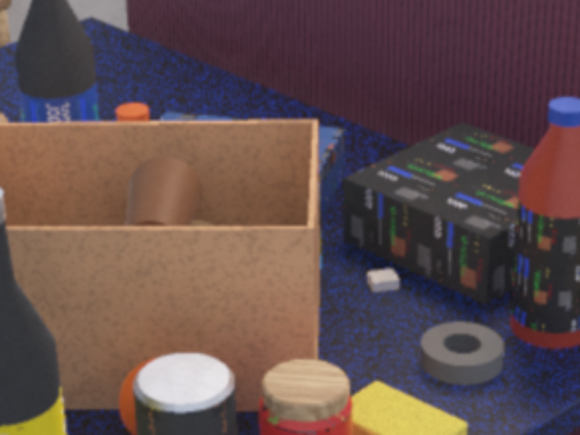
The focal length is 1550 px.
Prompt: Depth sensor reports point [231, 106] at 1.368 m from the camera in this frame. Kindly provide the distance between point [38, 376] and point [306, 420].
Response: about 0.159 m

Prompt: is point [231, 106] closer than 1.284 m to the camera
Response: no

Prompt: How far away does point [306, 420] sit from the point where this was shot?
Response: about 0.834 m

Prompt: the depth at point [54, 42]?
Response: about 1.094 m

